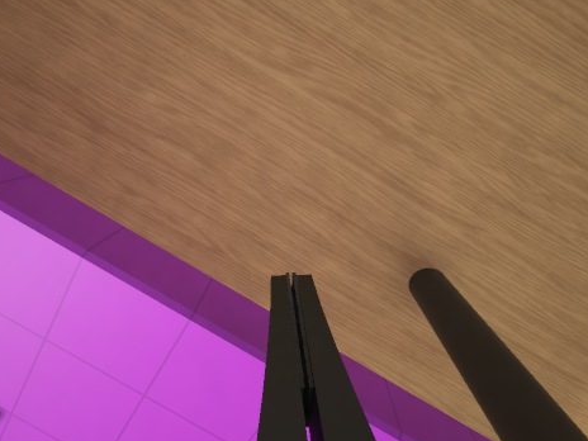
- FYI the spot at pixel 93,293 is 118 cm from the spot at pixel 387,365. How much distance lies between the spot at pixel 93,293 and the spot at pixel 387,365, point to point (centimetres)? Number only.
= 118
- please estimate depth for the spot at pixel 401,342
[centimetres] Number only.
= 114.7
